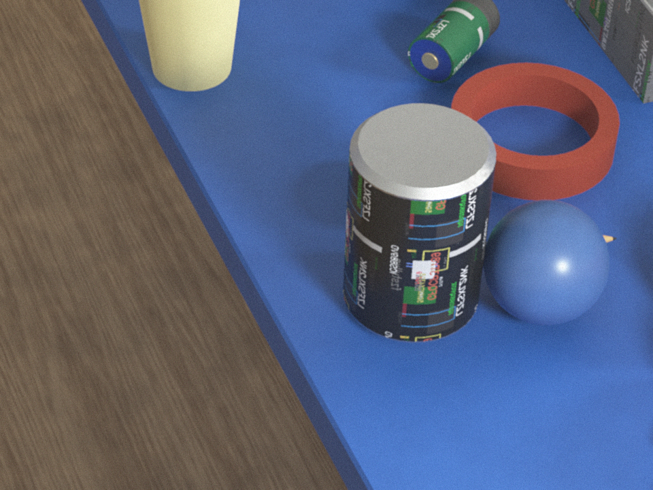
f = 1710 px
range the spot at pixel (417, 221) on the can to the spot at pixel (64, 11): 1.495 m
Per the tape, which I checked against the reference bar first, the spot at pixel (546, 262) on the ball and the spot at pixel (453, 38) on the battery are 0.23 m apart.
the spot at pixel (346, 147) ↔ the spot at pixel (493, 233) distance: 0.155 m
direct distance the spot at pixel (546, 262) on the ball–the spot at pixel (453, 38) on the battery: 0.23 m
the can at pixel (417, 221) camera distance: 0.852 m
